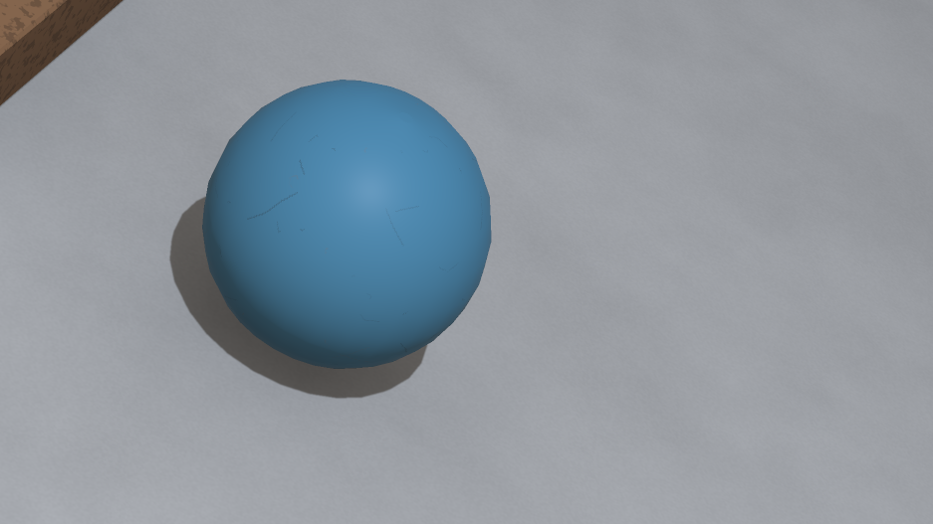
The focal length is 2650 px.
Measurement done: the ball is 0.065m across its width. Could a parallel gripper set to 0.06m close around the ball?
nope
